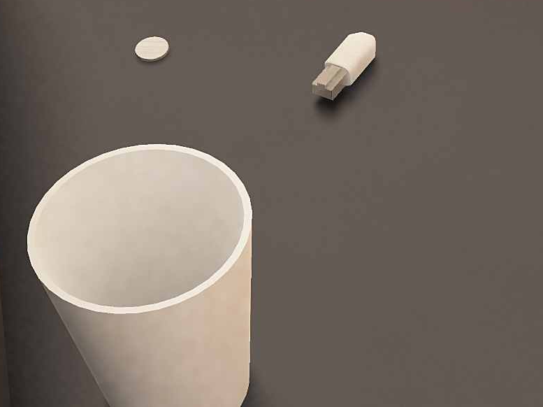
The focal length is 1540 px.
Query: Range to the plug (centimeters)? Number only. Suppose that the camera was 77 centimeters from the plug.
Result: 77
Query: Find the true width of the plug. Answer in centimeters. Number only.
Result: 1.7
